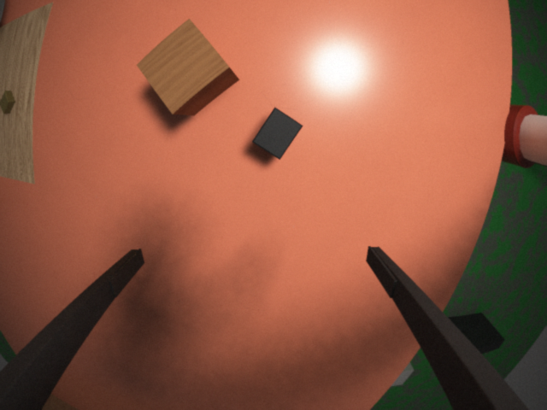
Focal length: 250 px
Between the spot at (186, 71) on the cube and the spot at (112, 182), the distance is 16.7 centimeters.
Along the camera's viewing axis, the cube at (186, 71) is 16.4 centimeters out.
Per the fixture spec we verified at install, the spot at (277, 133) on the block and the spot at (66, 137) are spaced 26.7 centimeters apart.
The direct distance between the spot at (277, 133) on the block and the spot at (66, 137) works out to 26.7 centimeters.
